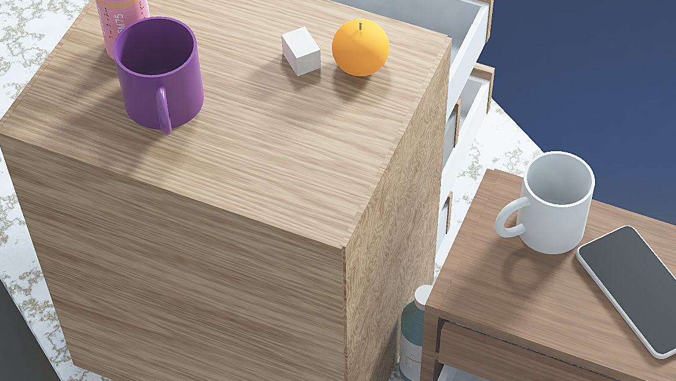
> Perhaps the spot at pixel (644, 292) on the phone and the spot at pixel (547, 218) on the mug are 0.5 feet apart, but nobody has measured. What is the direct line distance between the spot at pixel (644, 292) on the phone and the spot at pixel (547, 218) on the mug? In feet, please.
0.4 feet
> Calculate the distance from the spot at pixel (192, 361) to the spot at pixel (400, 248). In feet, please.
1 foot
